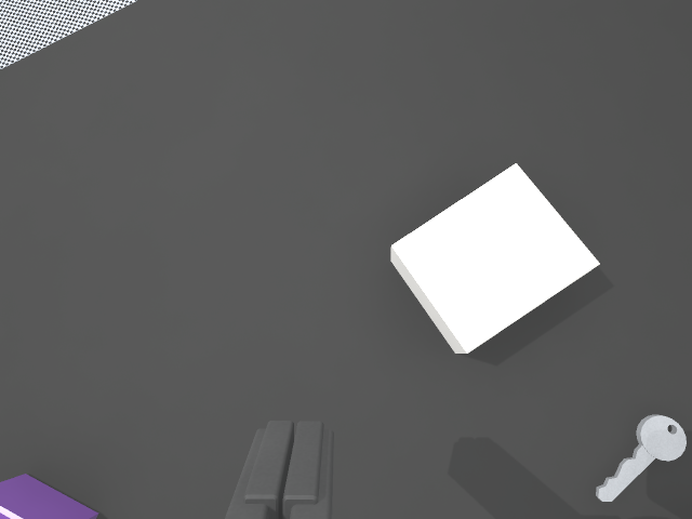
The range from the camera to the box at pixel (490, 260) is 186 millimeters.
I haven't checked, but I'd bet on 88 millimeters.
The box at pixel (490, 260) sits 186 millimeters from the camera.
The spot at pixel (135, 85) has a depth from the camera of 264 millimeters.
